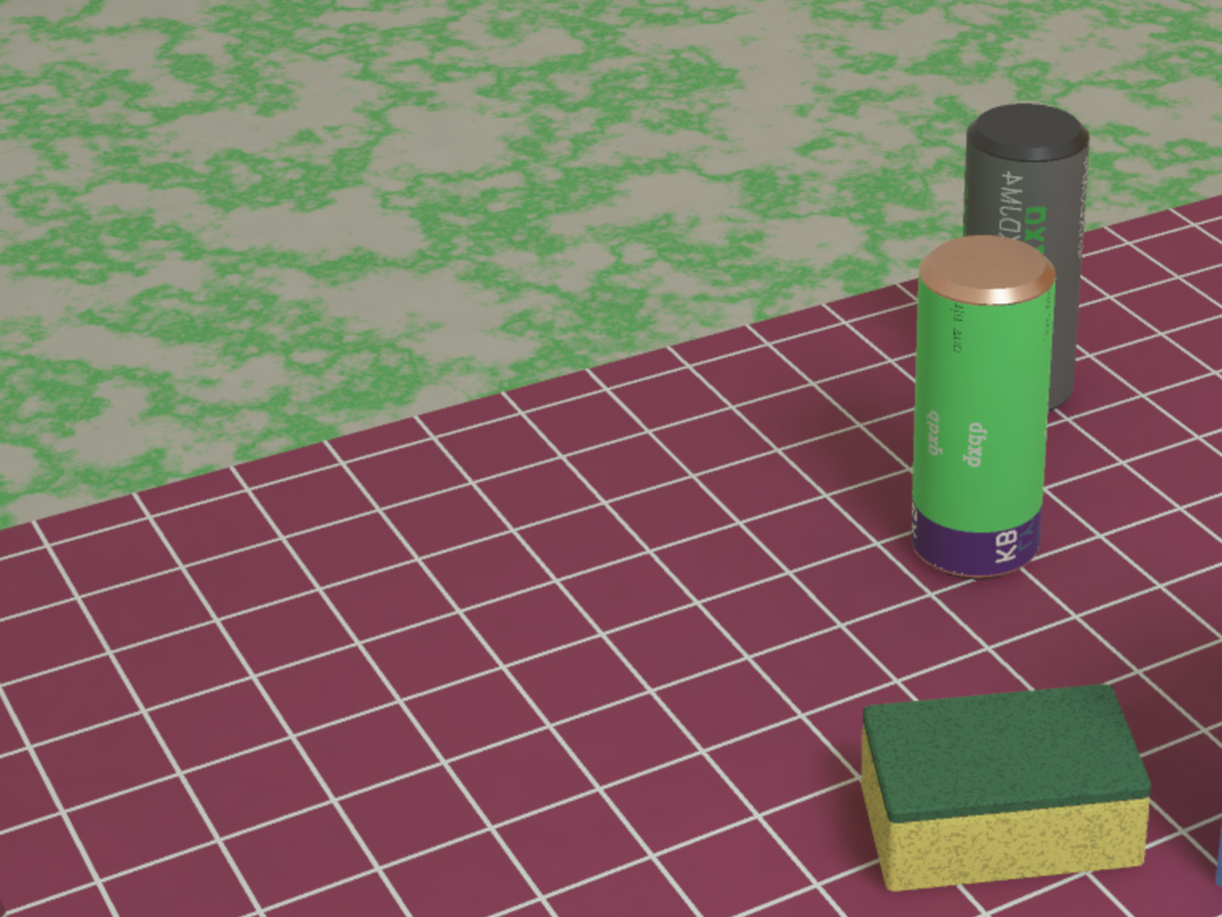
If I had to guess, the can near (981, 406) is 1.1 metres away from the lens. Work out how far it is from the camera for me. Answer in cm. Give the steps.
True size ≈ 5.2 cm
Edge pixels: (915, 404), (1047, 410)
Size in the image = √((1047 - 915)² + (410 - 404)²) = 132 px
Focal length ≈ 2550 px
Depth = focal length · true size / size in the image = 2550 · 5.2 / 132 = 100.5 cm
